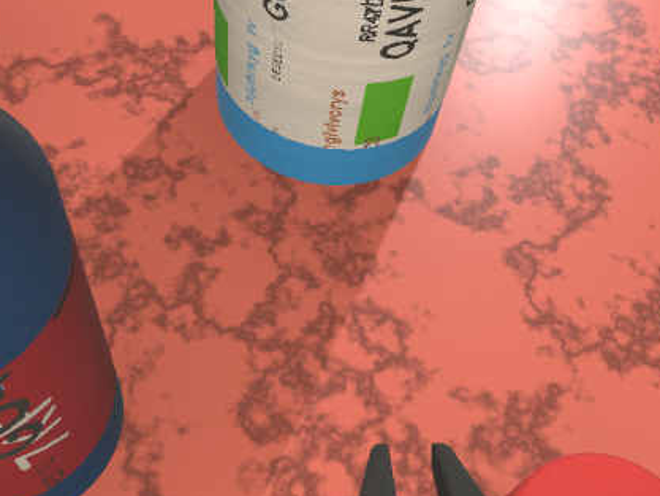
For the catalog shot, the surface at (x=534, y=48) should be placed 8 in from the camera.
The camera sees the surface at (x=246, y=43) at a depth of 7 in.
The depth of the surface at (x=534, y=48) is 10 in.
